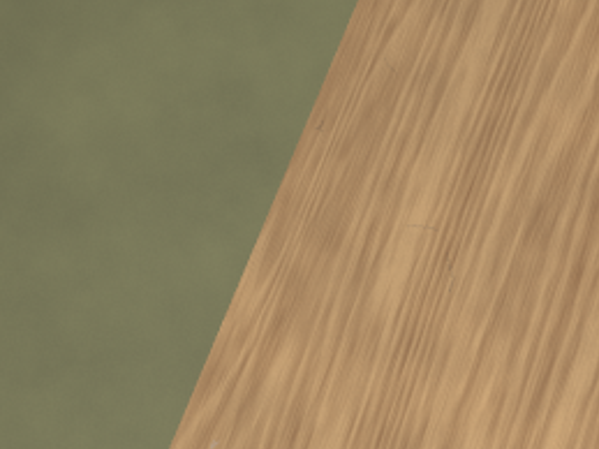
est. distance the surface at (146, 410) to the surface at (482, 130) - 13.8cm
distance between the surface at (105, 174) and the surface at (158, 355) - 6.3cm
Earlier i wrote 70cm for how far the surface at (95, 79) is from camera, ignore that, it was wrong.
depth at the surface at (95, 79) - 33.7cm
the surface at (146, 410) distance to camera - 29.2cm
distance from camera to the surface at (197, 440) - 28.6cm
